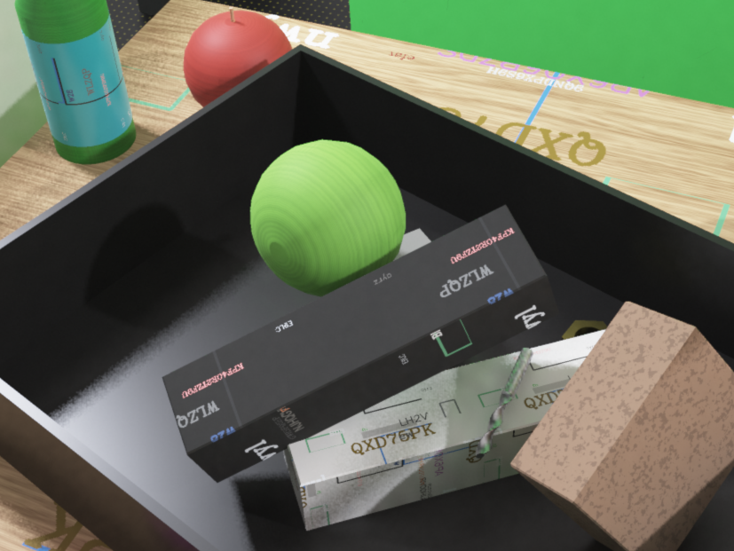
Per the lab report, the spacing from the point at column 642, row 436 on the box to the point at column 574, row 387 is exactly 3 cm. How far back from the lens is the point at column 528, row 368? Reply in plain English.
It's 48 cm away.
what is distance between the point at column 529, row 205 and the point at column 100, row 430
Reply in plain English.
Straight line: 21 cm.
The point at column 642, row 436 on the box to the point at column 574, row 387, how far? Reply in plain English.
3 cm
